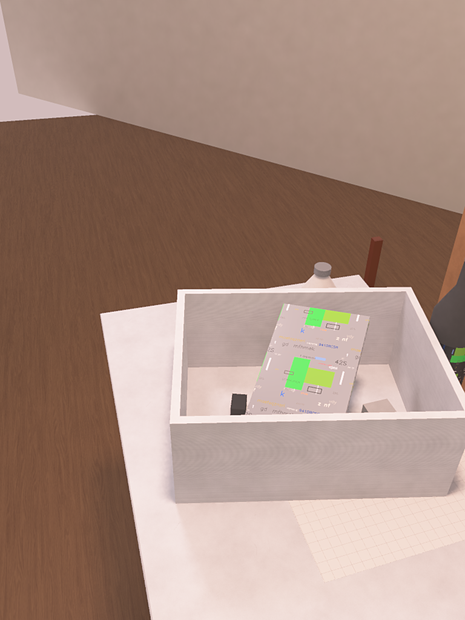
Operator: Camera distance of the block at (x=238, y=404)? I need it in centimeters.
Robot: Somewhere near 96 cm.
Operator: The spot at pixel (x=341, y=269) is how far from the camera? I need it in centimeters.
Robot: That's 307 cm.
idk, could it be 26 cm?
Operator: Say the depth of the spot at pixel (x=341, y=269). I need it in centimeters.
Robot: Close to 307 cm.
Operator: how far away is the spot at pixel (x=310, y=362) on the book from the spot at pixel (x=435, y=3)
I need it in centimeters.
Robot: Close to 299 cm.
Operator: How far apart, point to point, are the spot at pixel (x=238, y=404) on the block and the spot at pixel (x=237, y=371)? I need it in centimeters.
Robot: Close to 11 cm.
